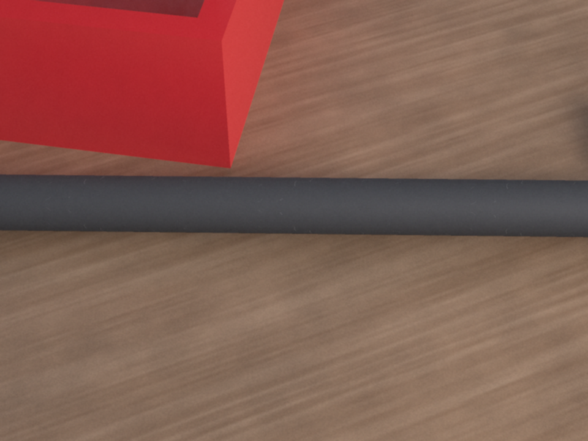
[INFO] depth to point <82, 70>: 51 centimetres
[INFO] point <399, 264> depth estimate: 49 centimetres
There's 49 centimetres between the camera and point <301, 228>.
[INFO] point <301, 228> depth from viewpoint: 49 centimetres
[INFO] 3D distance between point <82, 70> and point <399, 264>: 16 centimetres
